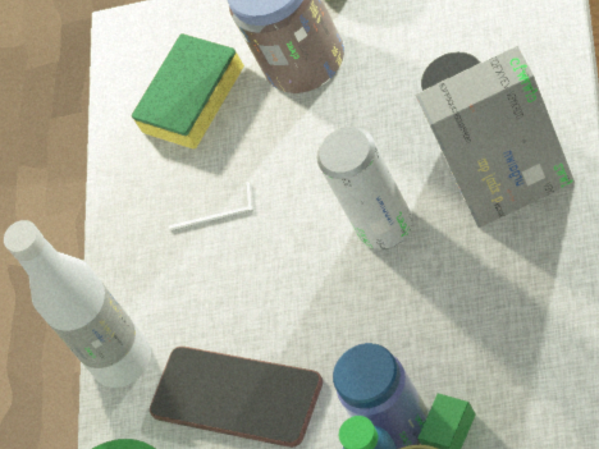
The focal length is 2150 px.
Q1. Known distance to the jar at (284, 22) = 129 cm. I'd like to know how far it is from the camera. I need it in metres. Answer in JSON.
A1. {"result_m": 1.29}

